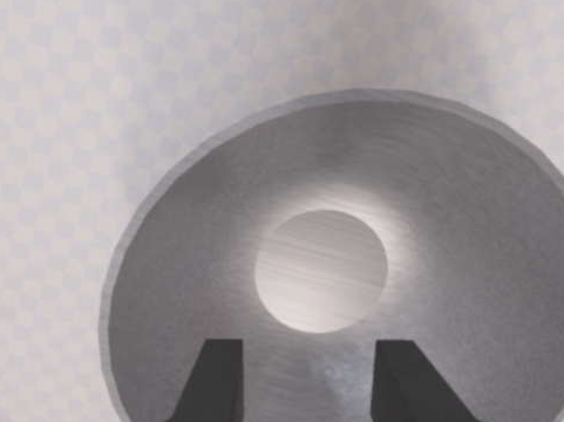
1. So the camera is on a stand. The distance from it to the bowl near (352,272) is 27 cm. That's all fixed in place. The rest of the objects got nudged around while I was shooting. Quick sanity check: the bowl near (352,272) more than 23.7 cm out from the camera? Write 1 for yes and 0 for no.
1
